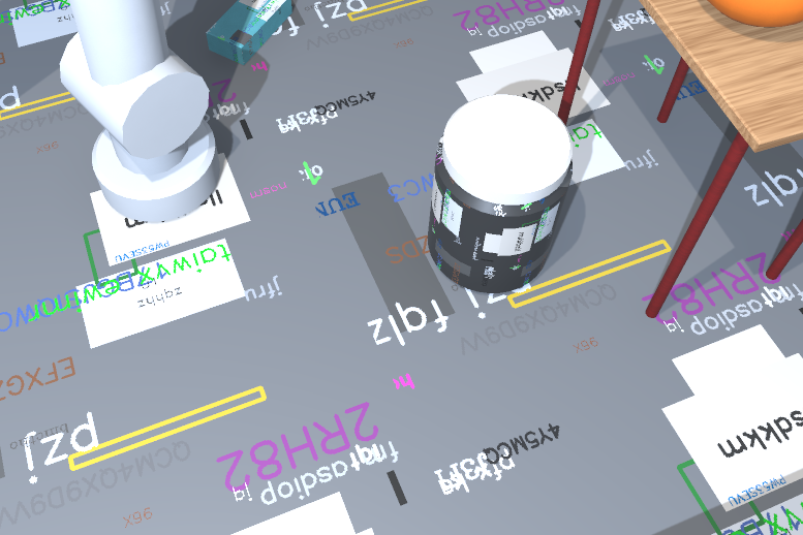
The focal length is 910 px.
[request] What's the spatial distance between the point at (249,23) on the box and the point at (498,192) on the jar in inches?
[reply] That's roughly 12.2 inches.
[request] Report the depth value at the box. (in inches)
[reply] 29.4 inches.
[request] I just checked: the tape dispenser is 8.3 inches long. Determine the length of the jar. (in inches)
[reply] Around 5.2 inches, longest side.
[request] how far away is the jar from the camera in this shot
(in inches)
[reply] Roughly 20.6 inches from the viewpoint.
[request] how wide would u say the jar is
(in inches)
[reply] About 3.1 inches.
